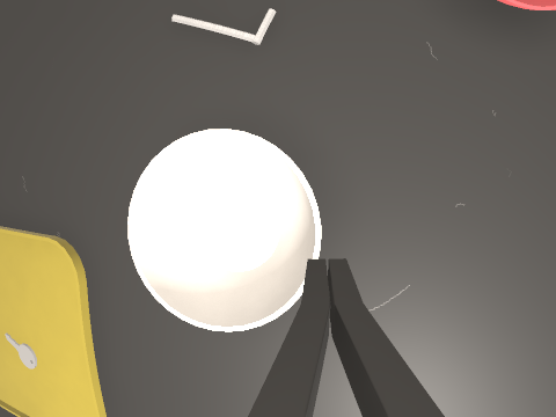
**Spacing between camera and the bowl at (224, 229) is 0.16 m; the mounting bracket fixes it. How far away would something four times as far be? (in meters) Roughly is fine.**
0.64 m.

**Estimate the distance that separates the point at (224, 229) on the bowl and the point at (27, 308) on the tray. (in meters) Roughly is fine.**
0.16 m.

